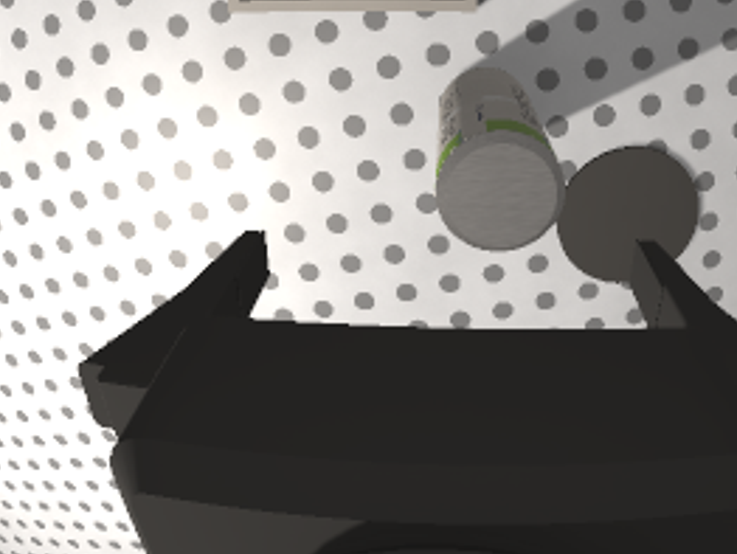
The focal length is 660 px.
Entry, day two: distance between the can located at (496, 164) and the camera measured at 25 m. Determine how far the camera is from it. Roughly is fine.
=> I think there's been a mix-up: it looks like 25 centimetres, not 25 m.
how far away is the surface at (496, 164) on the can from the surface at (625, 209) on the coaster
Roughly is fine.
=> 18 centimetres
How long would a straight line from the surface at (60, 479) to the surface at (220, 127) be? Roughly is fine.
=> 41 centimetres
